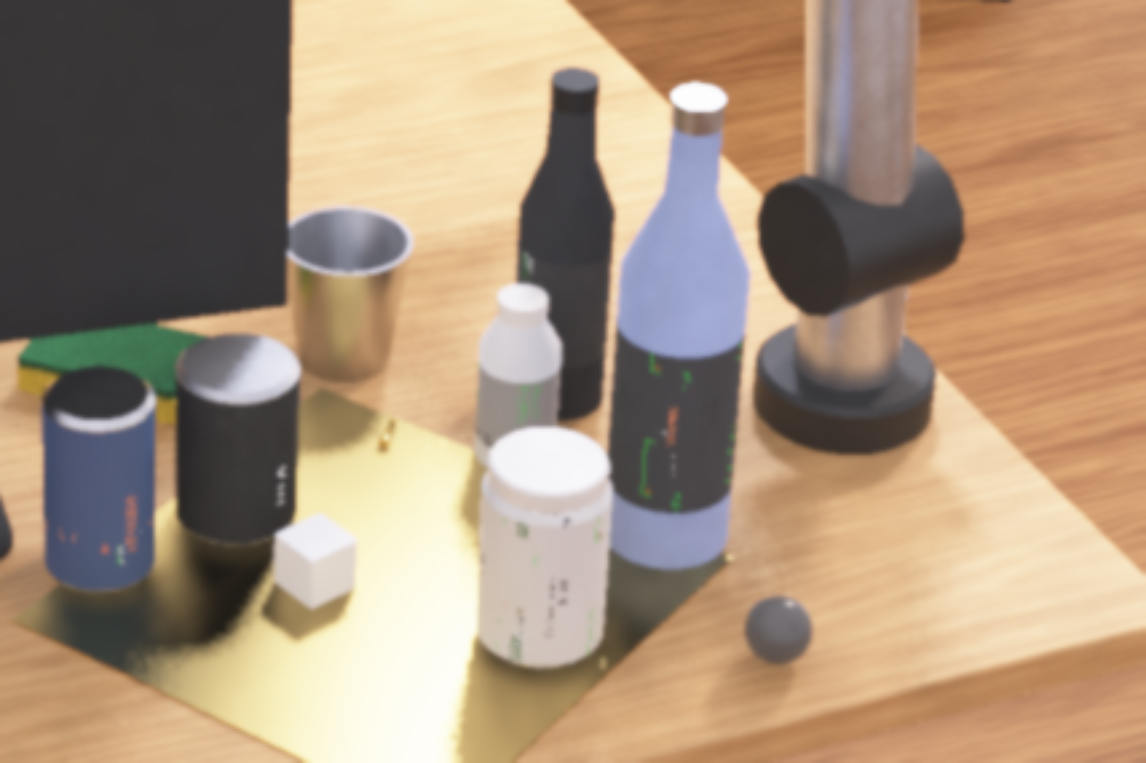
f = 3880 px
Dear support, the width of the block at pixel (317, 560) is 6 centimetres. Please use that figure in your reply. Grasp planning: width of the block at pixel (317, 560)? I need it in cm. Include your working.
Actual size = 6.0 cm, as given
No estimate is needed, so the answer is 6.0 cm.
